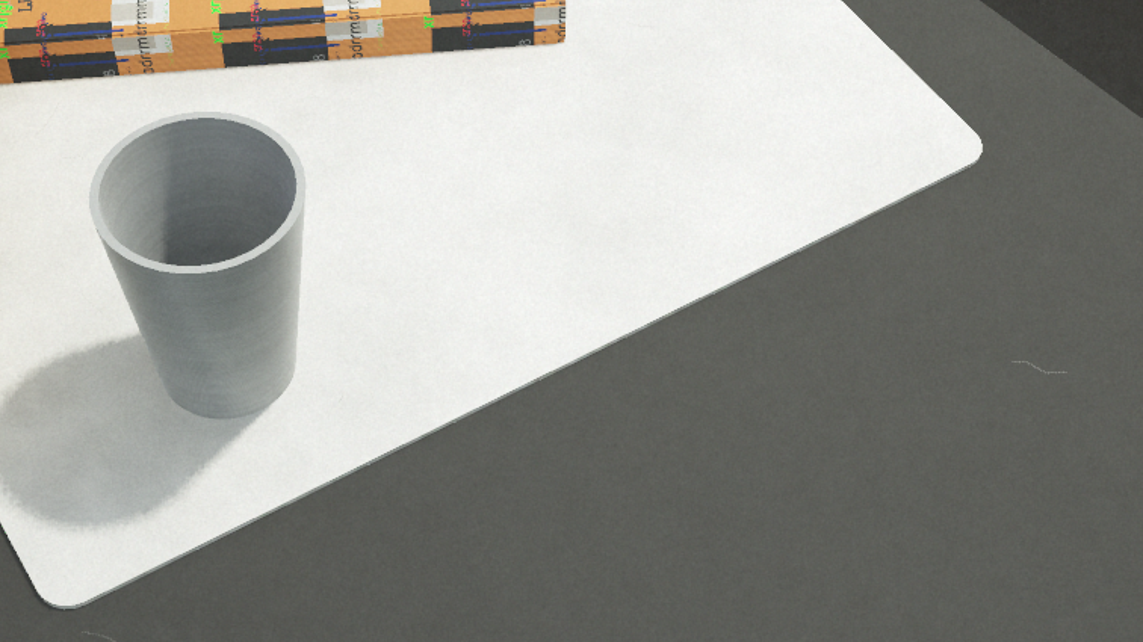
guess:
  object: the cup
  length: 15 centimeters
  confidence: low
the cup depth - 70 centimeters
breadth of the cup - 6 centimeters
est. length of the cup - 11 centimeters
